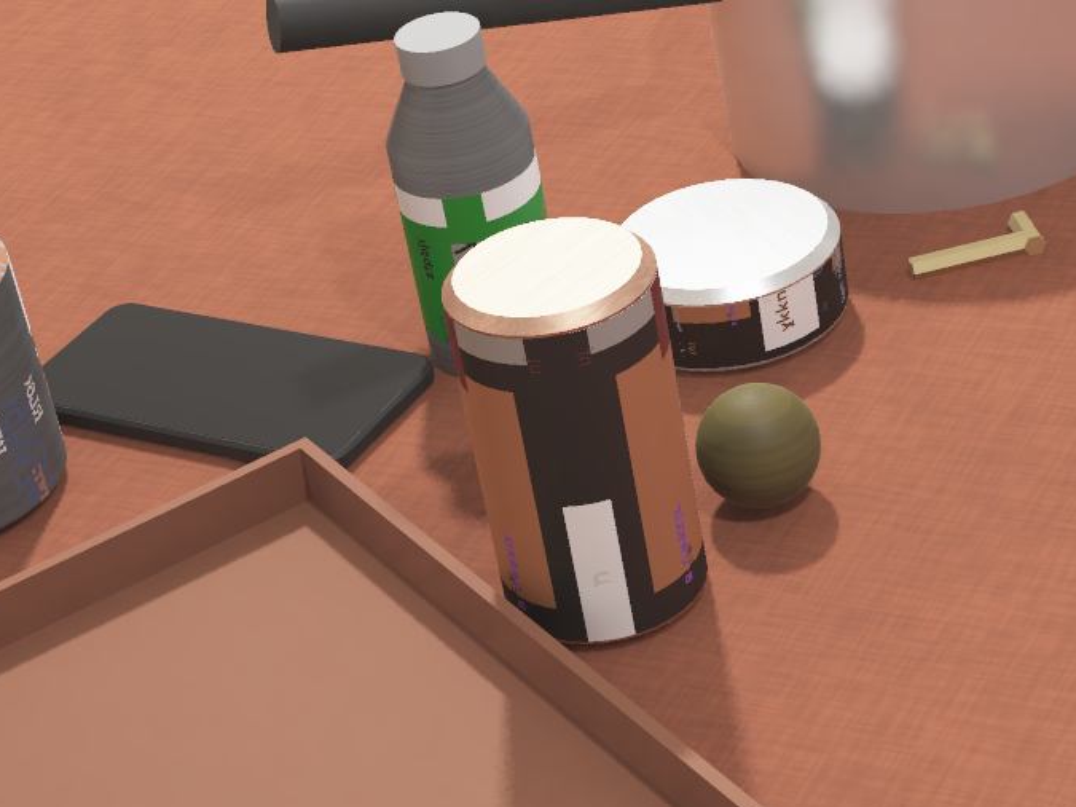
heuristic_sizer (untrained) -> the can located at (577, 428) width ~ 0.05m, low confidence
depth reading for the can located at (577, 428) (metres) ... 0.964
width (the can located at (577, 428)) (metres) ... 0.064
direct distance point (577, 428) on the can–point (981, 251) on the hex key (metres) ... 0.258
